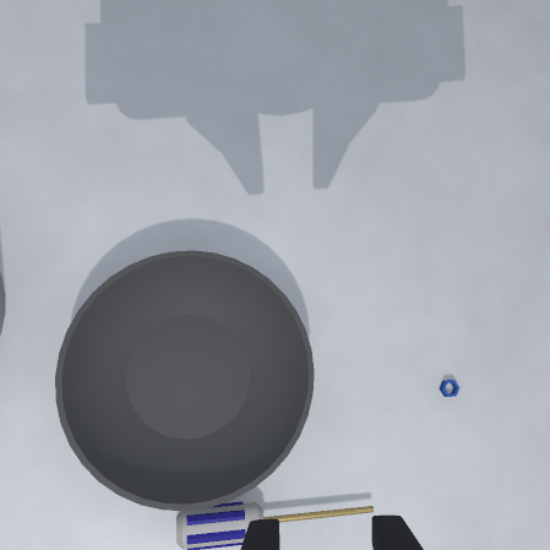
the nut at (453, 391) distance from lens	13 inches
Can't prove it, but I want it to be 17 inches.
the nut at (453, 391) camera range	13 inches
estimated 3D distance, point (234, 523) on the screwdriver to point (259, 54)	11 inches
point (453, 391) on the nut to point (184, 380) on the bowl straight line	6 inches
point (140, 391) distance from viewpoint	12 inches
